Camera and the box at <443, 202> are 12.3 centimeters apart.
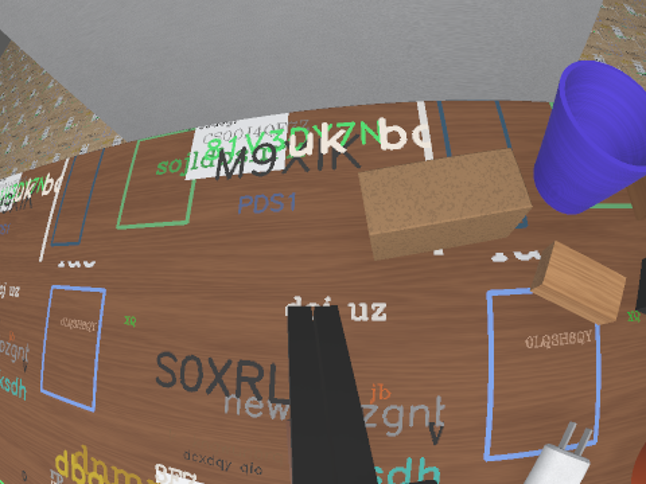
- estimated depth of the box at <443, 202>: 12.3 centimeters.
